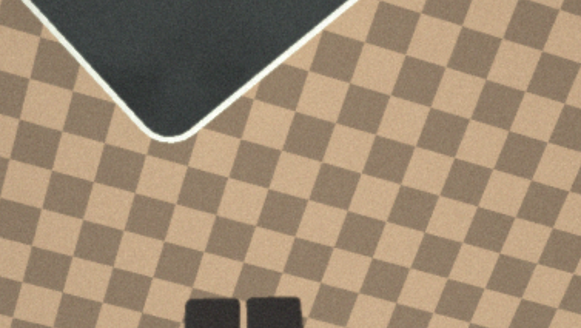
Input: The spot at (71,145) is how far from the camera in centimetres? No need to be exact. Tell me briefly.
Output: Its depth is about 22 cm.
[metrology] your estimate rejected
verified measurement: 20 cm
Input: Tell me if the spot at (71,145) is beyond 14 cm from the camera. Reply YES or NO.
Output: YES
